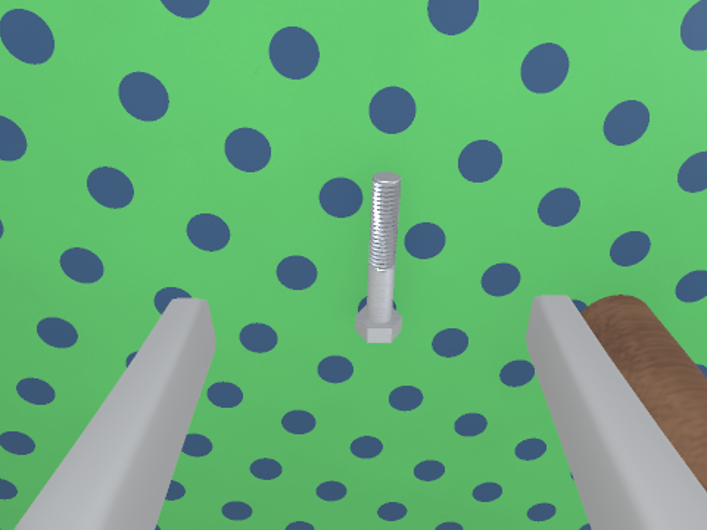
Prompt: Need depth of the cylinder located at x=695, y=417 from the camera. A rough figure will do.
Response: 0.13 m.

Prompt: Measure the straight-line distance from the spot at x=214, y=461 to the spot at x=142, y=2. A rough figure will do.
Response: 0.16 m.

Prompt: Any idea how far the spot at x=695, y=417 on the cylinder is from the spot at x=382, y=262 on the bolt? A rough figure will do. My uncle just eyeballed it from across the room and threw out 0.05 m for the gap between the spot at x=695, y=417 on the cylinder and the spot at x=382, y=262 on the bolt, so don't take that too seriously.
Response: 0.09 m.

